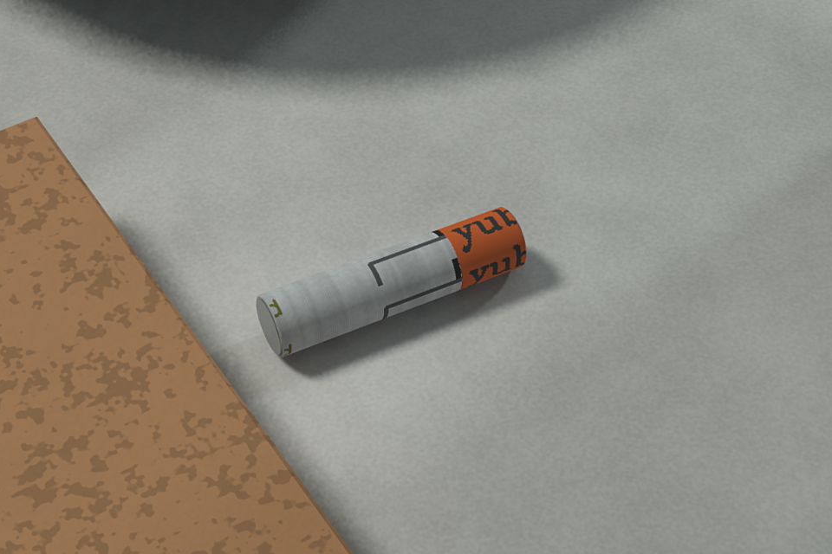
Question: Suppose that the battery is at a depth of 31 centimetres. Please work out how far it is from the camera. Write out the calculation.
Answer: Depth ≈ 31.0 cm, as given
Answer: 31.0 cm
